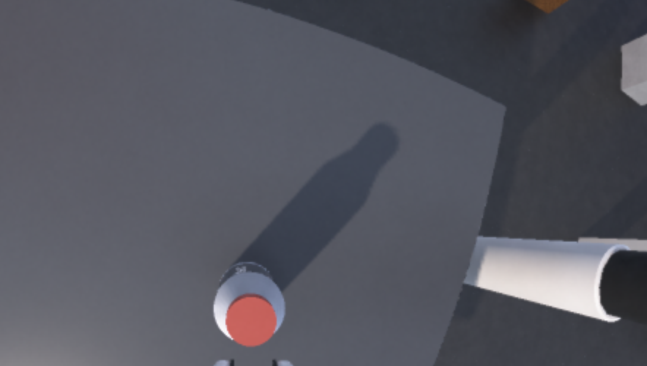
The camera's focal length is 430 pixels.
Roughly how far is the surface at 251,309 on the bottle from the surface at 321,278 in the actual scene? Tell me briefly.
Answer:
That's roughly 139 mm.
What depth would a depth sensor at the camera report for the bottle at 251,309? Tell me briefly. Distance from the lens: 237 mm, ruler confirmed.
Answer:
237 mm.
